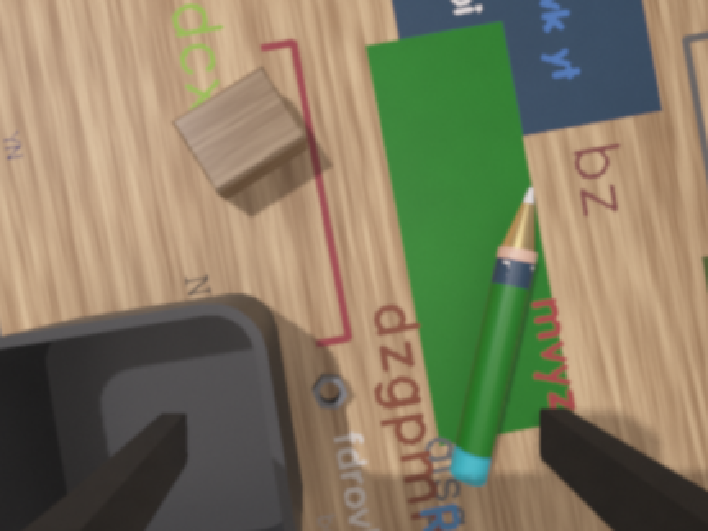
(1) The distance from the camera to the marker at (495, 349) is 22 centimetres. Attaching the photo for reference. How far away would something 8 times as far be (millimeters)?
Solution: 1760
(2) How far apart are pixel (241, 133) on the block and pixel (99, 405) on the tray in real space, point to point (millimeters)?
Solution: 157
